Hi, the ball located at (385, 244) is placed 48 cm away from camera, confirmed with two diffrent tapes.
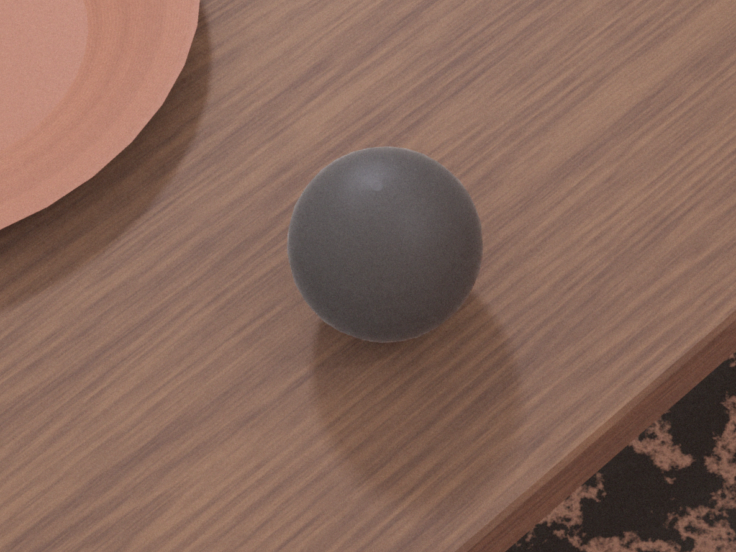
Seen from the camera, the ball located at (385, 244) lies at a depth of 48 cm.
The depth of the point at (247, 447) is 51 cm.
